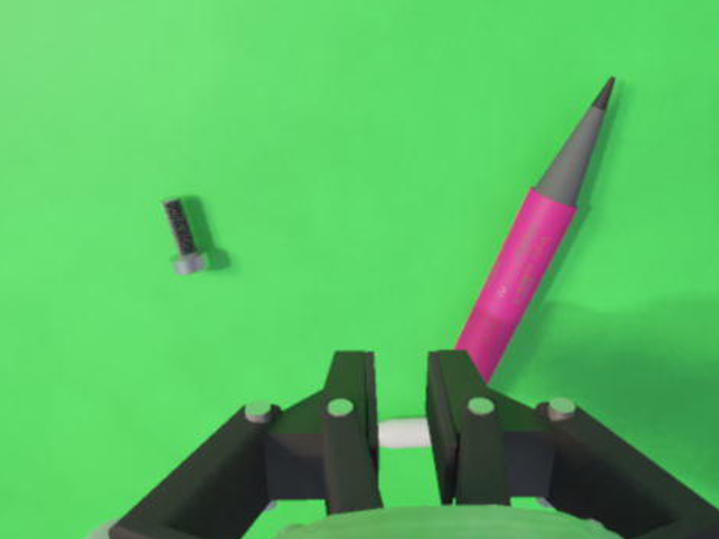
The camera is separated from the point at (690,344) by 7.9 inches.
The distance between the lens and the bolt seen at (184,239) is 7.1 inches.
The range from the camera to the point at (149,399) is 8.3 inches.
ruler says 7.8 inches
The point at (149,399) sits 7.8 inches from the camera.
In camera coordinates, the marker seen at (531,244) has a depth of 6.4 inches.
